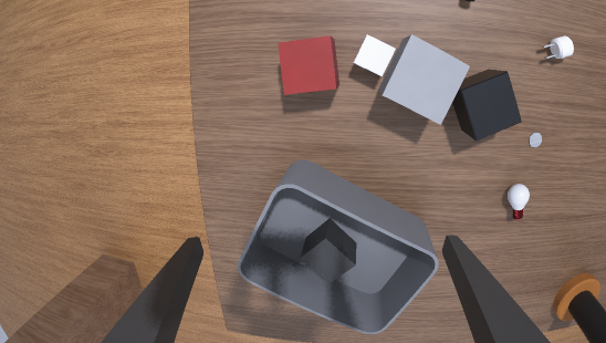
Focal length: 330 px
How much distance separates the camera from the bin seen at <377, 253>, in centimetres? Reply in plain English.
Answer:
Maybe 41 centimeters.
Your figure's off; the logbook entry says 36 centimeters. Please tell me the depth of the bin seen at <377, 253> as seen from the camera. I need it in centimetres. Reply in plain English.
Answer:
It's 36 centimeters, as stated.
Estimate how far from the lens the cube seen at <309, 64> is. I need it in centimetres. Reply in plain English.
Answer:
26 centimeters.
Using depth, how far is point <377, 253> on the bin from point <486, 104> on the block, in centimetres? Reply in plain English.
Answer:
It comes to 20 centimeters.
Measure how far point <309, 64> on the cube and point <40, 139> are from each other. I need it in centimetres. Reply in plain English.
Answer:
It comes to 175 centimeters.
